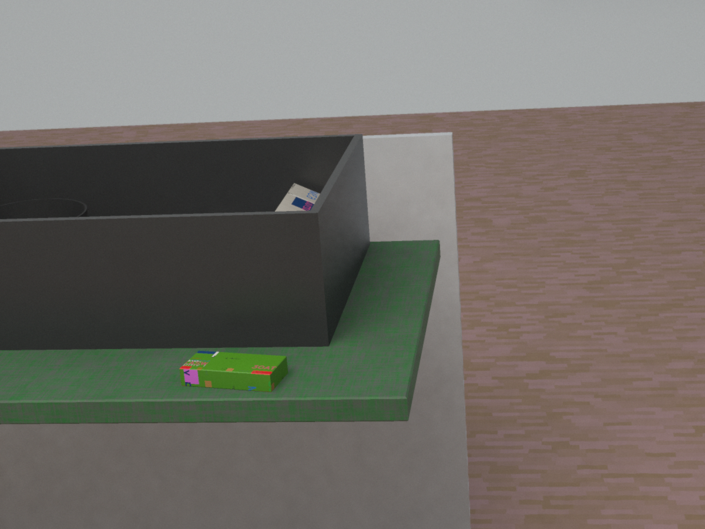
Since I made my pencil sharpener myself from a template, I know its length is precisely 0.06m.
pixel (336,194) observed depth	1.64m
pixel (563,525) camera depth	2.5m
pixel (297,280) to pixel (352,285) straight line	0.23m
